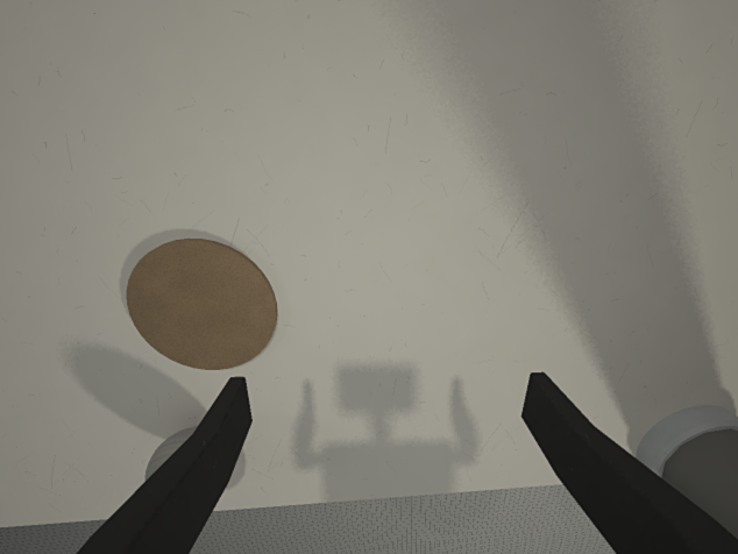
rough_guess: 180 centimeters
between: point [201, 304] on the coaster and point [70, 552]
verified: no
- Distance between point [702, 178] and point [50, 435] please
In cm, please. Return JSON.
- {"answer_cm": 50.4}
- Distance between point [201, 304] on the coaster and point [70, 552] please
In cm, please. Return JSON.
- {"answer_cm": 204.1}
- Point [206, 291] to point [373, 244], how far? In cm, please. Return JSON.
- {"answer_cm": 11.5}
